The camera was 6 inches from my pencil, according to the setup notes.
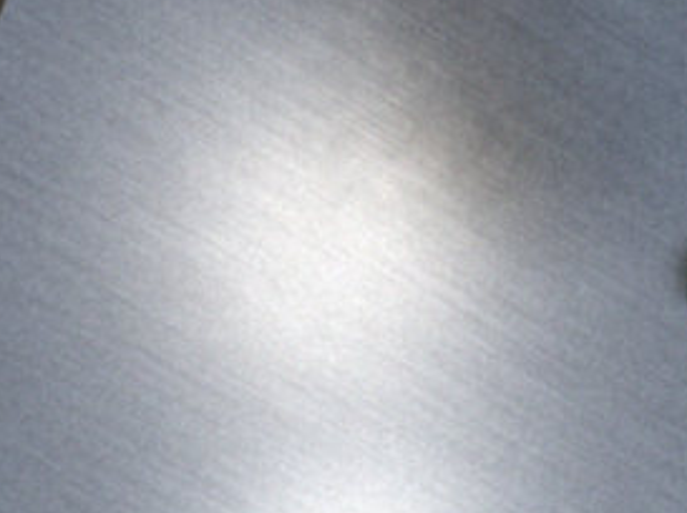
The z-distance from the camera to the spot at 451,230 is 9 inches.
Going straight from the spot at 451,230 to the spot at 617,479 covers 3 inches.
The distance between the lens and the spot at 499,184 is 9 inches.
